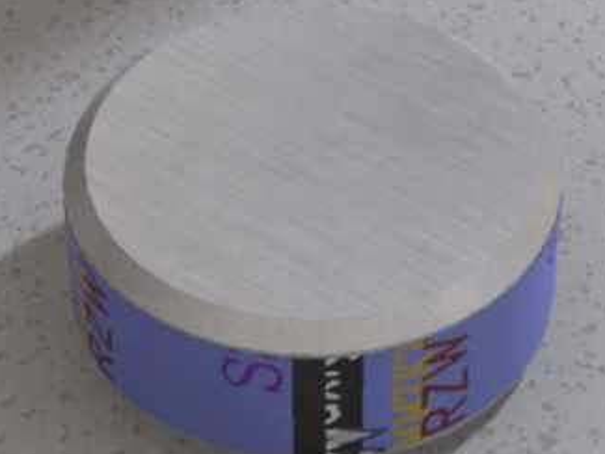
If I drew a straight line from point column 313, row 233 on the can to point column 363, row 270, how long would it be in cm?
Approx. 1.2 centimetres
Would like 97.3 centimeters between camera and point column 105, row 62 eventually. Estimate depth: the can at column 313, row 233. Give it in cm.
Approx. 50.5 centimetres
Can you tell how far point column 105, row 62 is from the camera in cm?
Approx. 58.7 centimetres
